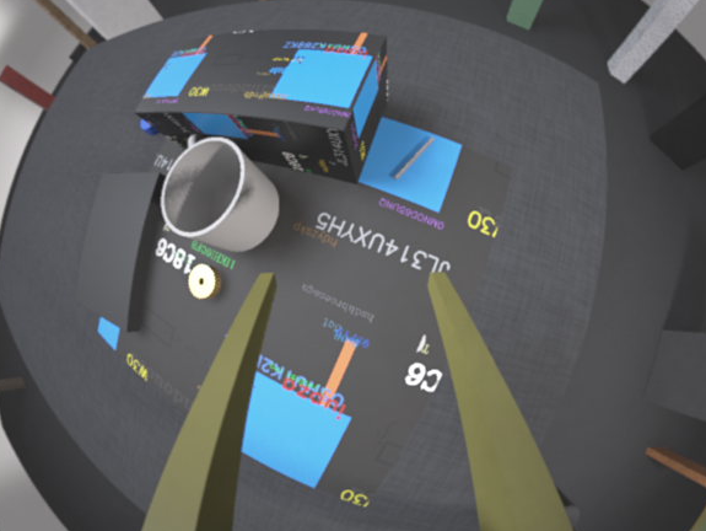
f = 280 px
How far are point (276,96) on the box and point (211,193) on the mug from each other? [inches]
5.6 in
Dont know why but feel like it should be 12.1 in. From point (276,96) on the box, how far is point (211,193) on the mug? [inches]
5.6 in
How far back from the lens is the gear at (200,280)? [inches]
10.3 in
